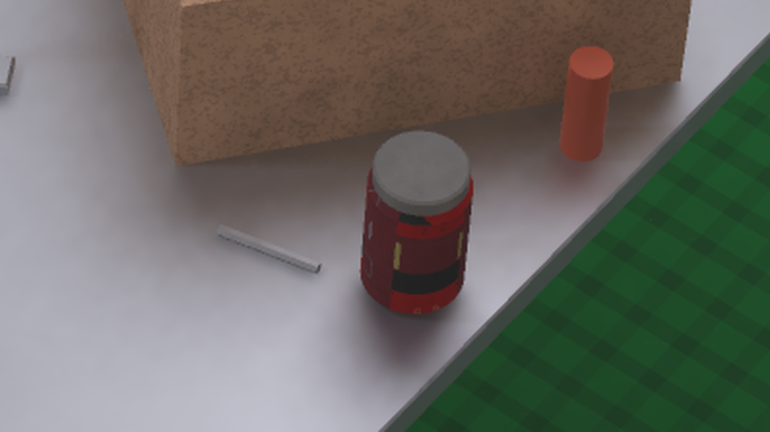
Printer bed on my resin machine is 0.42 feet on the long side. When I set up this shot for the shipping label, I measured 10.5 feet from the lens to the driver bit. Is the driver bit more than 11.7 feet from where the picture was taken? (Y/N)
N

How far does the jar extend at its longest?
approximately 0.4 feet

